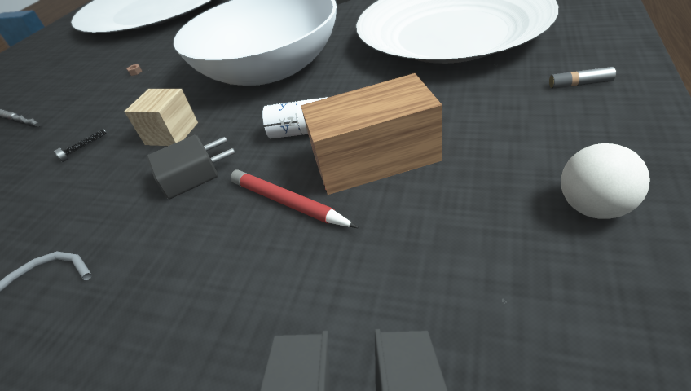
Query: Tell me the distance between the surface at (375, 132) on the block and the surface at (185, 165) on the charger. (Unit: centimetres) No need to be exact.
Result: 14 centimeters.
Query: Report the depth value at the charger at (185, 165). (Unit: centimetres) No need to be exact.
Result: 29 centimeters.
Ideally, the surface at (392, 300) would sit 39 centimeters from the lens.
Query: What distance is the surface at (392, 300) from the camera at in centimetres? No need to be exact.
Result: 21 centimeters.
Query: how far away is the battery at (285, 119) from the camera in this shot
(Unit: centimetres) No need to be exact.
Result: 31 centimeters.
